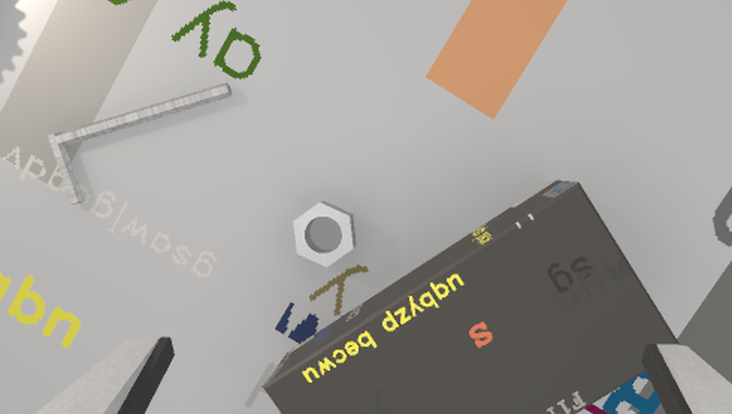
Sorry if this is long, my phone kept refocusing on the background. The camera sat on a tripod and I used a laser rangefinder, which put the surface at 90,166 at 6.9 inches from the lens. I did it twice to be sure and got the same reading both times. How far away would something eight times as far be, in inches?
55.2 inches.
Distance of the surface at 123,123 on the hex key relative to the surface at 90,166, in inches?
0.6 inches.
